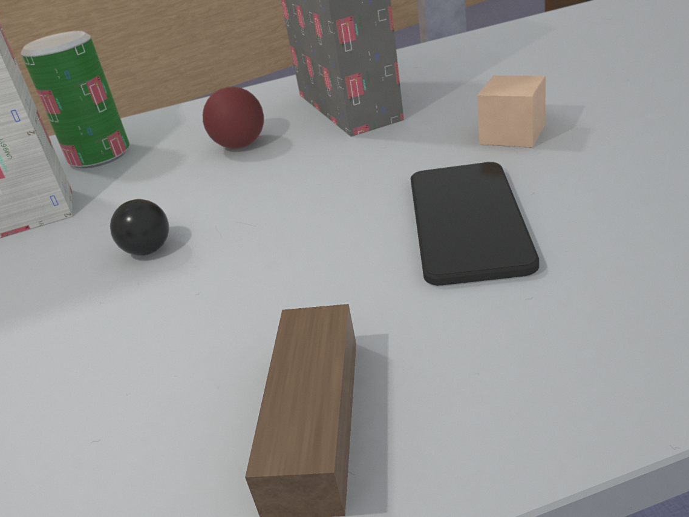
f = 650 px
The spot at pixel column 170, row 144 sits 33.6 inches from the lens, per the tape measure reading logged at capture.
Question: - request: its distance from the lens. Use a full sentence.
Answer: The z-distance from the camera to the spot at pixel column 170, row 144 is 33.6 inches.

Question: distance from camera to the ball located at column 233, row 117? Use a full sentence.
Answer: The ball located at column 233, row 117 sits 29.7 inches from the camera.

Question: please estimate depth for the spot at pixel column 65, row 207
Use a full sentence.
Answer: The spot at pixel column 65, row 207 is at a depth of 27.9 inches.

